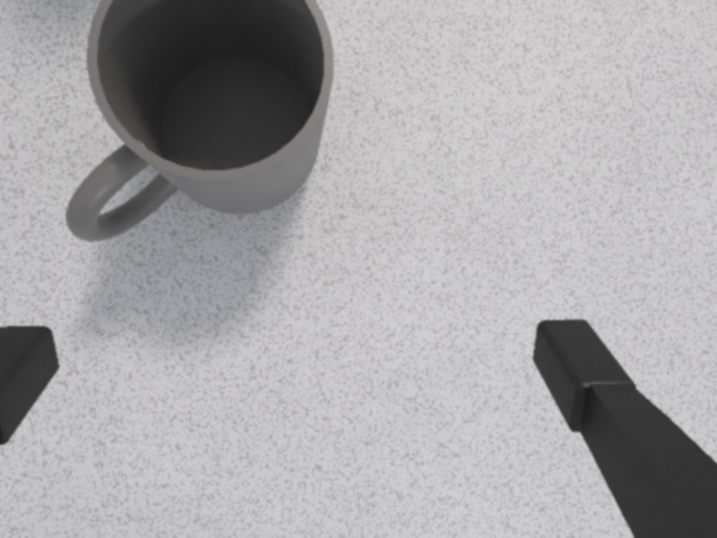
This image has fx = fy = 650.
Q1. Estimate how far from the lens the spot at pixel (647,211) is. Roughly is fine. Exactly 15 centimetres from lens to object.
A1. 15 centimetres, going by the figure you gave.

